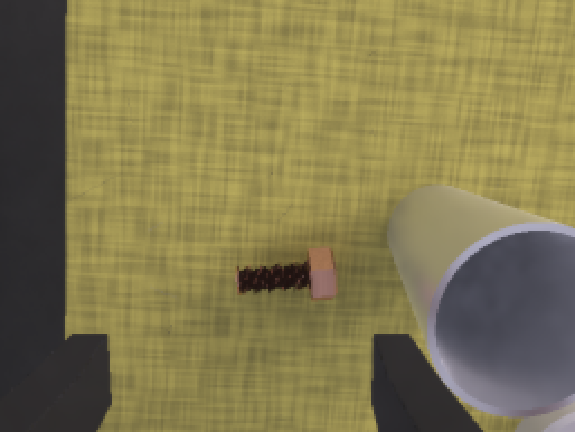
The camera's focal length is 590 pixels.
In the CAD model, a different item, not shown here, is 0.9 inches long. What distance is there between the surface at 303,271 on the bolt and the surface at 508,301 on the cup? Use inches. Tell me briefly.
Approximately 3.9 inches.

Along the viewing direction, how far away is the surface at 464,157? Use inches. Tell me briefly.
Maybe 12.3 inches.

